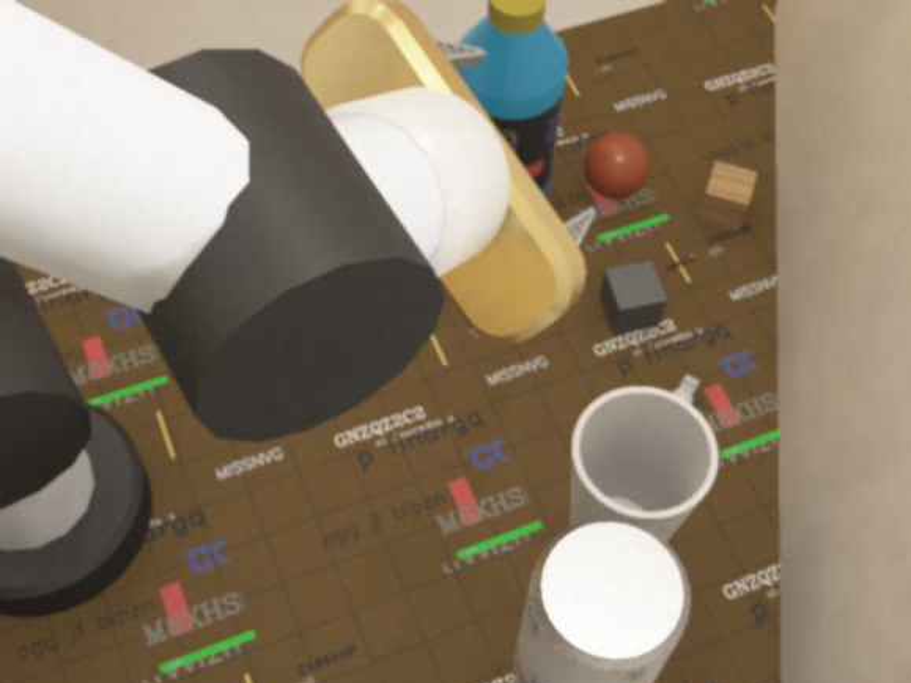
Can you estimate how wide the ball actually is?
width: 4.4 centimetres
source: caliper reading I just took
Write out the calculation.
True size = 4.4 cm (from the question)
No estimate is needed, so the answer is 4.4 cm.
